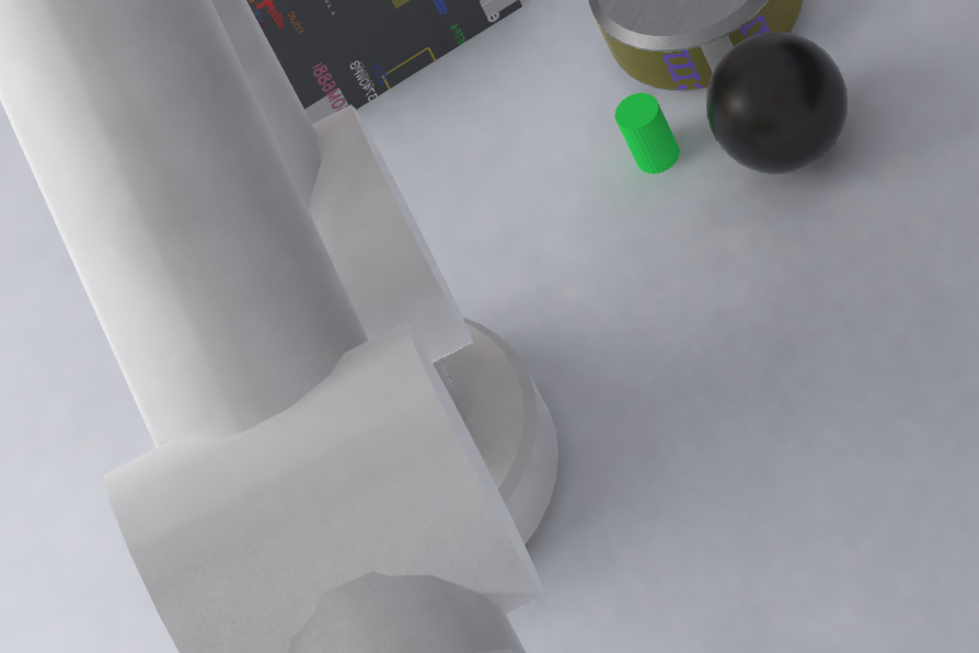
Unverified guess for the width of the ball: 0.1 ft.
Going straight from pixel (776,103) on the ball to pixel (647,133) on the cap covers 0.2 ft.
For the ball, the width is 0.2 ft.
